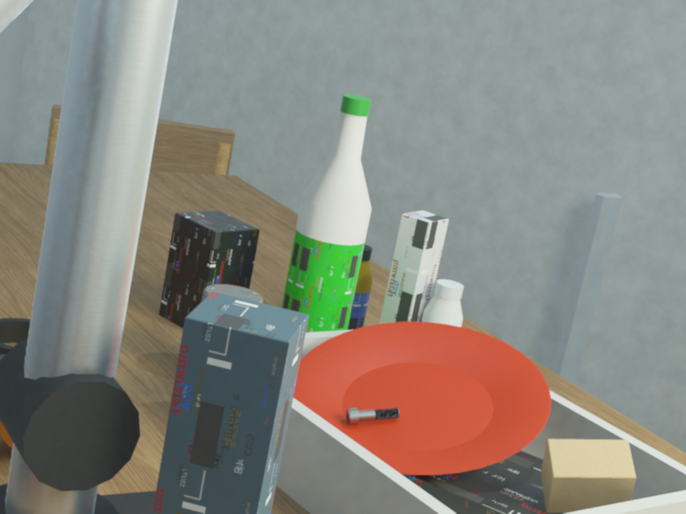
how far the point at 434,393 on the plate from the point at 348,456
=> Approximately 0.196 m
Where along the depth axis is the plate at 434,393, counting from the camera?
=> Approximately 1.265 m
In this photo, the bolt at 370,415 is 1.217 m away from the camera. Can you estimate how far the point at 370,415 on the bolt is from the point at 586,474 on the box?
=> Approximately 0.211 m
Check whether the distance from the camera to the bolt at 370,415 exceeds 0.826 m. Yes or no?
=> Yes
